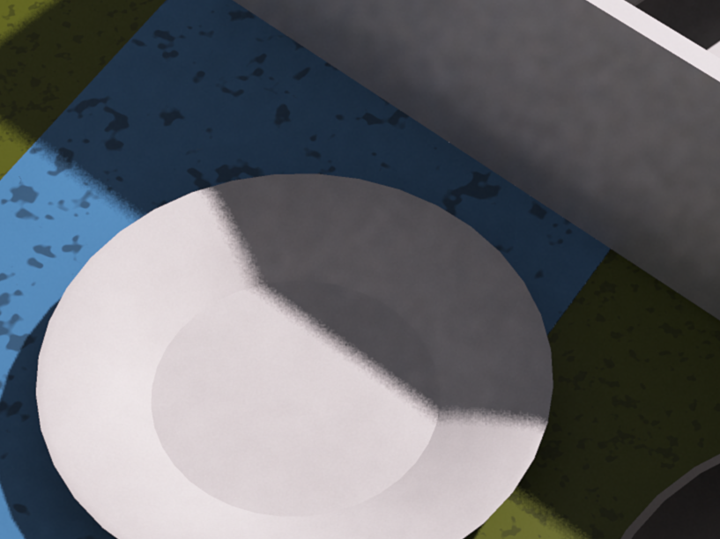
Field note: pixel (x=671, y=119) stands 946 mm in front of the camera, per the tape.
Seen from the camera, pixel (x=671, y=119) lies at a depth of 946 mm.
